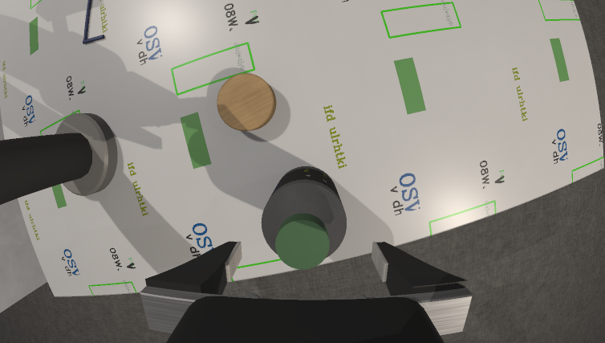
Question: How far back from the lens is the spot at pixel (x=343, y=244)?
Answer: 285 mm

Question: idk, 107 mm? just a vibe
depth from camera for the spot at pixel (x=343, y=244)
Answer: 285 mm

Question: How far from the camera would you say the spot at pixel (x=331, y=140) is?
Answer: 271 mm

